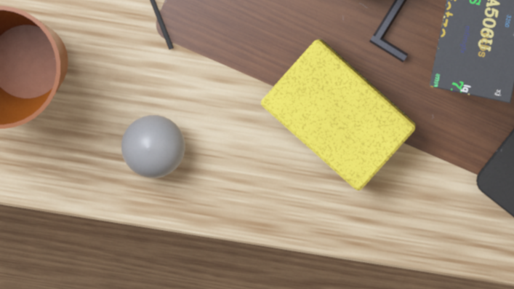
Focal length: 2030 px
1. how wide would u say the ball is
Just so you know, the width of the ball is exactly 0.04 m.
The width of the ball is 0.04 m.
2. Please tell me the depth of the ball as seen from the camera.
In camera coordinates, the ball has a depth of 1.29 m.
